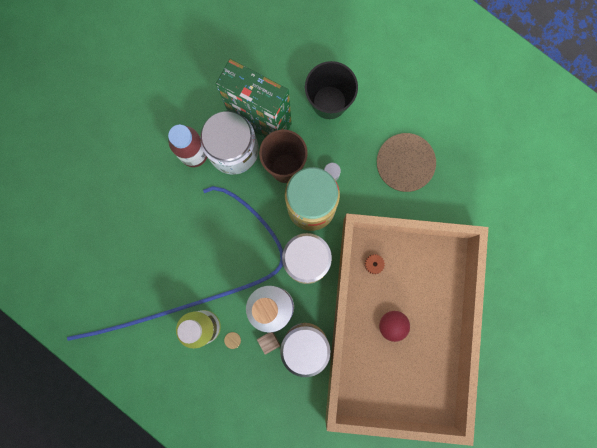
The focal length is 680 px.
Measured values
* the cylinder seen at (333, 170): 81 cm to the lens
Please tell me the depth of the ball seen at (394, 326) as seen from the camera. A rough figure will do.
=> Roughly 78 cm.
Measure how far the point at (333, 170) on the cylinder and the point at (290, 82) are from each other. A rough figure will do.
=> Roughly 13 cm.
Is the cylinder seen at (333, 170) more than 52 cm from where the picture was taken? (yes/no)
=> Yes.
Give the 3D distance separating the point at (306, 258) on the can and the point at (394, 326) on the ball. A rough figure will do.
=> Roughly 14 cm.
